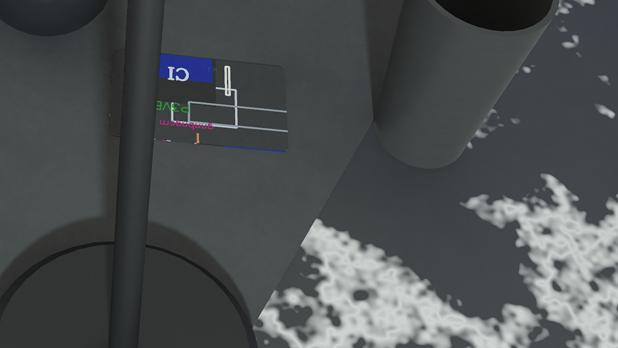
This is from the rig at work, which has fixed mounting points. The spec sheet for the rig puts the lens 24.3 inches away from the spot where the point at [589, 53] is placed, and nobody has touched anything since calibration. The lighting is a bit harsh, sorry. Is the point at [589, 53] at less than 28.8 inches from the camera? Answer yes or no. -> Yes
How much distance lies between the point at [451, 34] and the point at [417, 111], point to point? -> 1.9 inches
